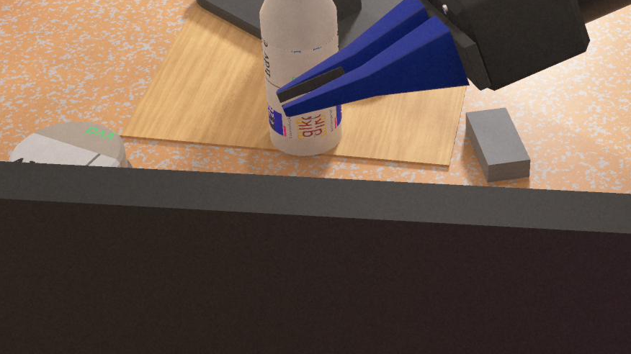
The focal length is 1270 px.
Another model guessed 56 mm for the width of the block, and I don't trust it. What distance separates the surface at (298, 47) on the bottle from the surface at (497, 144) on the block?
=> I'd say 156 mm.
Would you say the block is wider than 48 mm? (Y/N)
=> N
